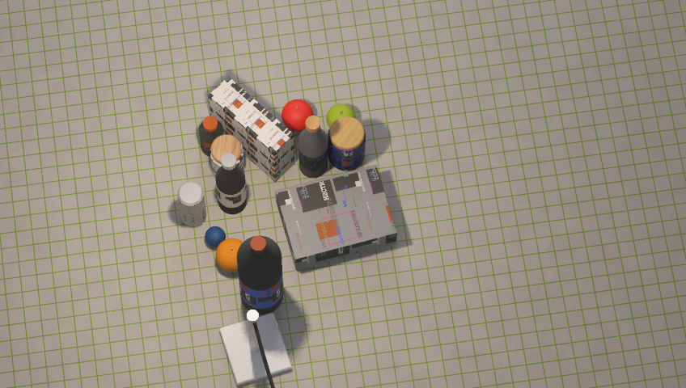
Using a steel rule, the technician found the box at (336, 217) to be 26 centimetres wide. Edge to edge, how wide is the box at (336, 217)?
26 centimetres
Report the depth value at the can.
573 centimetres
